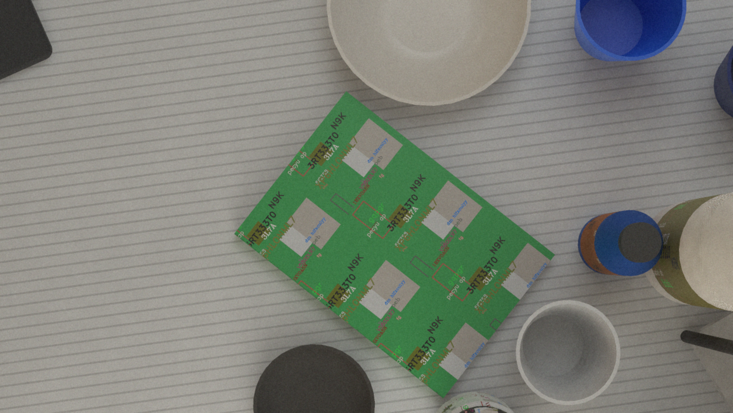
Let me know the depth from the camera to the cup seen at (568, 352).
Approximately 49.2 in

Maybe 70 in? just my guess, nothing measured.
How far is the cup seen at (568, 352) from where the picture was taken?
Approximately 49.2 in

